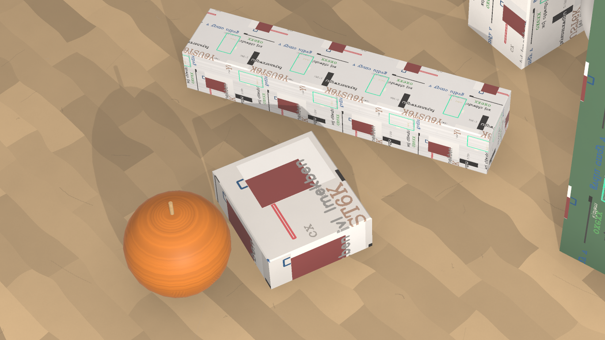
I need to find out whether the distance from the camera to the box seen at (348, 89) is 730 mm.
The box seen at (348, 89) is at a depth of 1055 mm.
